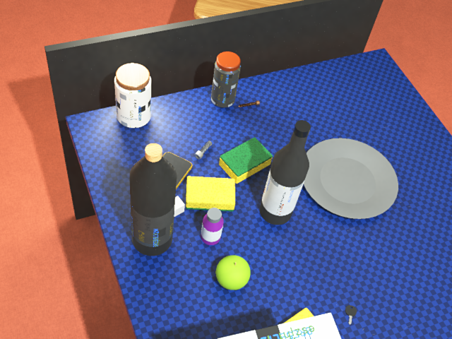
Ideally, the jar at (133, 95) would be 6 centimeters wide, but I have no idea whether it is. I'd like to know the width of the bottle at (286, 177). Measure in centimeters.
7 centimeters

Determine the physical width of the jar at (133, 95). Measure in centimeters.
8 centimeters

